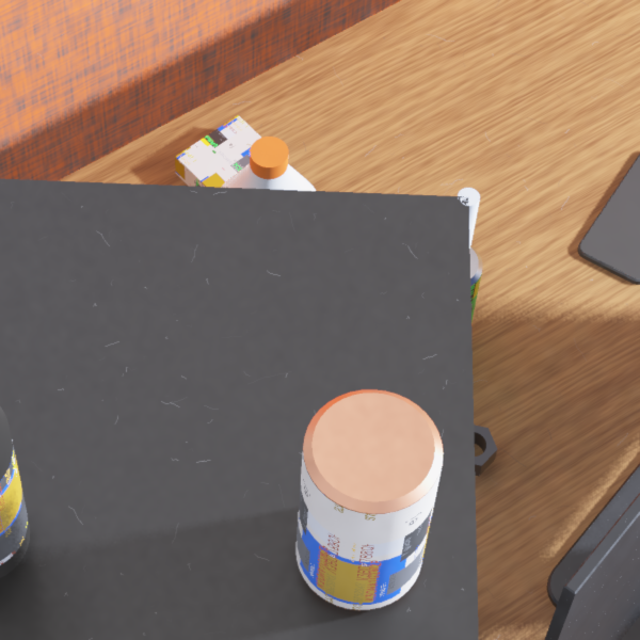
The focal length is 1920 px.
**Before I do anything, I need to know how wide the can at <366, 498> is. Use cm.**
That'd be about 6.4 centimetres.

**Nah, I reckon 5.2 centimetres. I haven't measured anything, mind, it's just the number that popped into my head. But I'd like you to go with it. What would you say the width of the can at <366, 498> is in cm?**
Looks like 6.4 centimetres.

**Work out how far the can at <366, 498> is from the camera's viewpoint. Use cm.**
89 centimetres.

